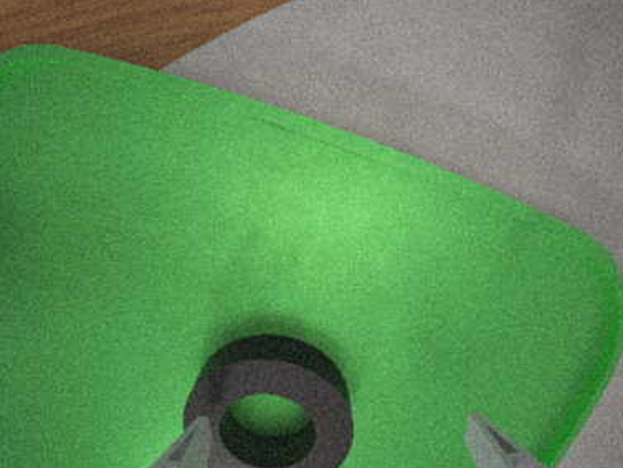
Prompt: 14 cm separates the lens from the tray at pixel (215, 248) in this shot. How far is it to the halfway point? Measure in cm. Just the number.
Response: 7

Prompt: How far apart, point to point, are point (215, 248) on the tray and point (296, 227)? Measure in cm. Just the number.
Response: 2.8

